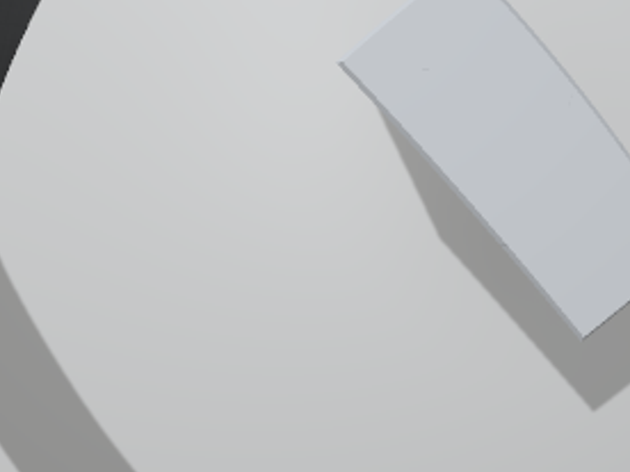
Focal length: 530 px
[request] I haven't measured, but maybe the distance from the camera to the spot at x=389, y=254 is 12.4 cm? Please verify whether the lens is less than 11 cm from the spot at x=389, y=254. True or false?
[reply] False.
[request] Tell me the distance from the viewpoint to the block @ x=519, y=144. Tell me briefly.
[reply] About 9 cm from the camera.
